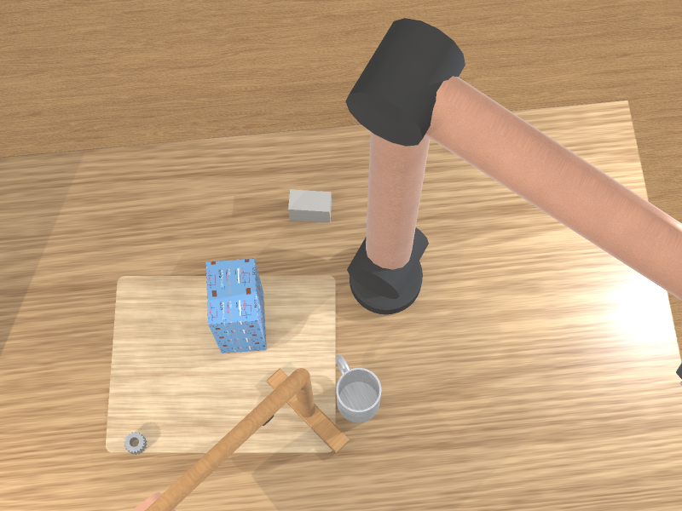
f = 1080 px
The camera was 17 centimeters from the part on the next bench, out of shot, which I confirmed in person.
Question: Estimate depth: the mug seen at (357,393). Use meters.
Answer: ~1.713 metres

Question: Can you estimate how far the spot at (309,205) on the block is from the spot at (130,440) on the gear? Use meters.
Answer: ~0.471 metres

